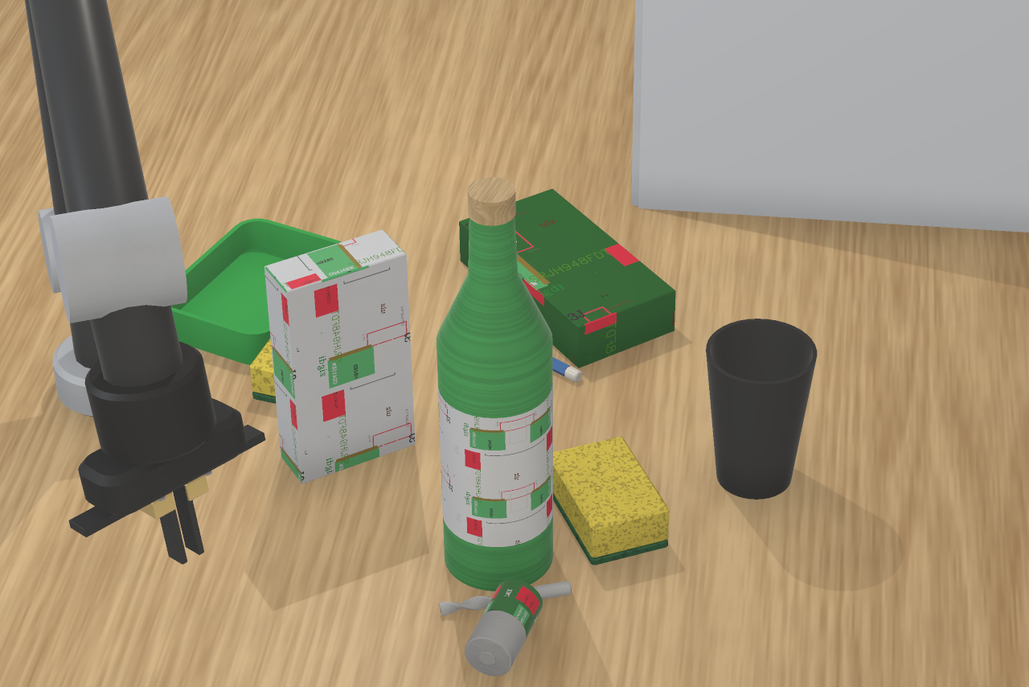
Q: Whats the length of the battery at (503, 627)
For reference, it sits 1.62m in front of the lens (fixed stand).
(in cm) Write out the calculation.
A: Distance from the camera = 162.0 cm (your figure)
Edge pixels: (480, 671), (528, 584)
Span in pixels = sqrt((528 - 480)**2 + (671 - 584)**2) = 99 px
Focal length ~ 2450 px
Real span = distance from the camera * span in pixels / focal length = 162.0 * 99 / 2450 = 6.5 cm
